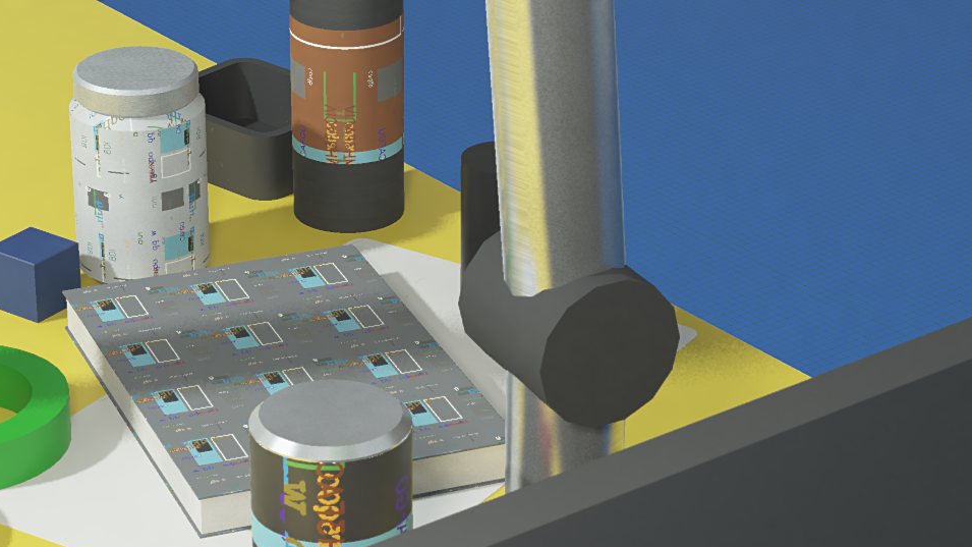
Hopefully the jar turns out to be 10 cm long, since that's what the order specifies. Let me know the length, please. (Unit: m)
roughly 0.12 metres
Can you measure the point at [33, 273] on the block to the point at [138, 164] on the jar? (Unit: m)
roughly 0.08 metres
